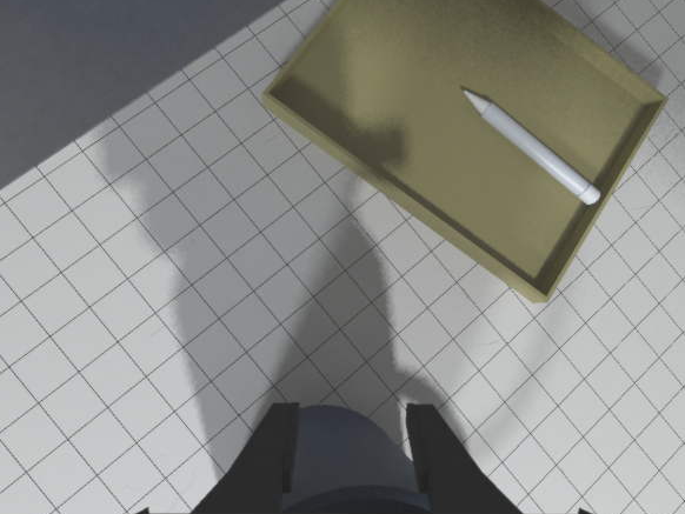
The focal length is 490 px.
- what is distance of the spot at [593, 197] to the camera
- About 245 millimeters
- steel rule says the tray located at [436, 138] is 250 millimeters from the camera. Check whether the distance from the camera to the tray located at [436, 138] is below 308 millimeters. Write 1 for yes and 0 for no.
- 1
